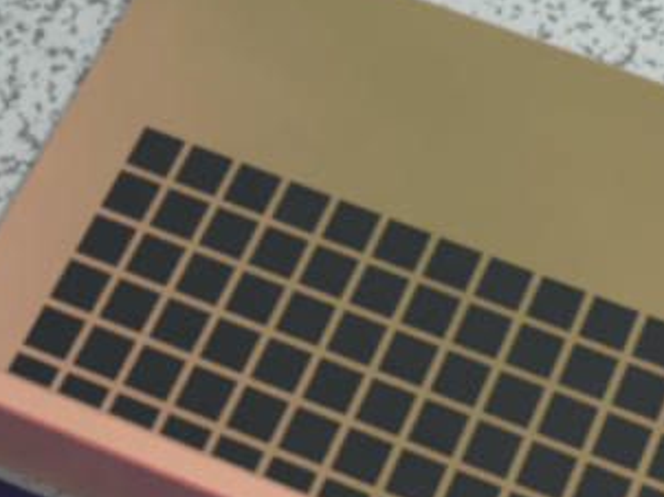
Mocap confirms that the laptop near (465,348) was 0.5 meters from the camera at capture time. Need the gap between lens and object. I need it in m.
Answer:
I'll go with the given 0.5 meters.
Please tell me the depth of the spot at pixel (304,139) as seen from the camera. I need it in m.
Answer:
It's 0.531 meters away.
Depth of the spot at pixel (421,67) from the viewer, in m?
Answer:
Depth: 0.539 meters.
